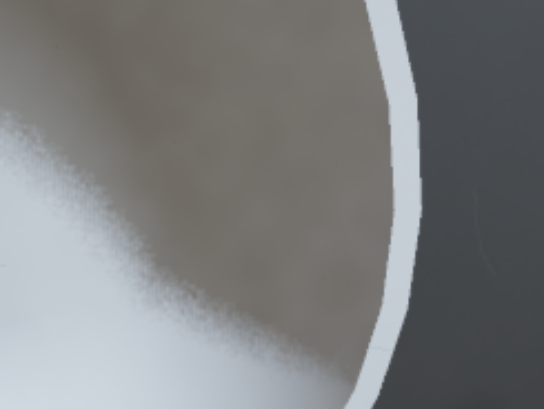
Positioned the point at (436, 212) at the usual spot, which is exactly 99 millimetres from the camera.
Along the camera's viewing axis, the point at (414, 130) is 66 millimetres out.
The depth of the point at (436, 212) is 99 millimetres.
